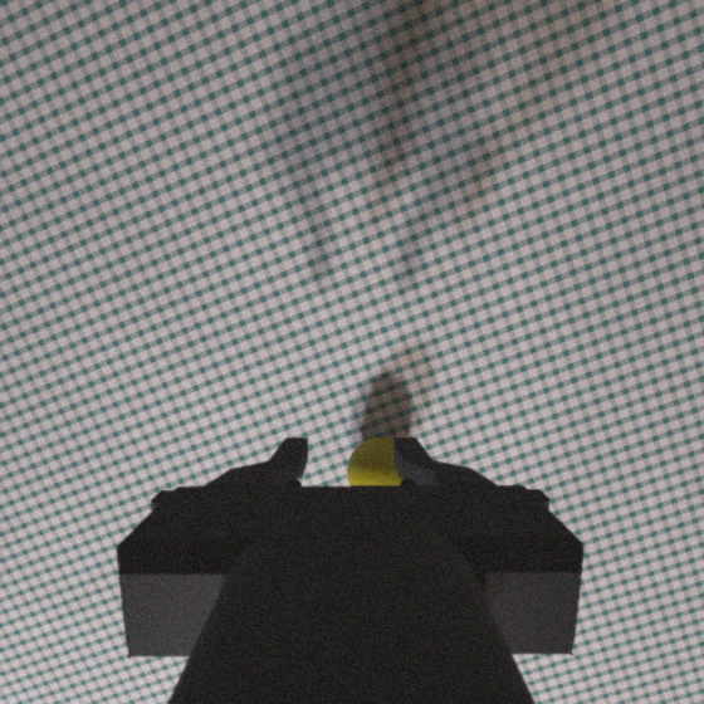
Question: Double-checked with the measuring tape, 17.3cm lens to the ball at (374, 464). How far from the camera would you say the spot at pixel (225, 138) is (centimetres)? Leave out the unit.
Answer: 19

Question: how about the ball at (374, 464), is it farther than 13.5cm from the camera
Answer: yes

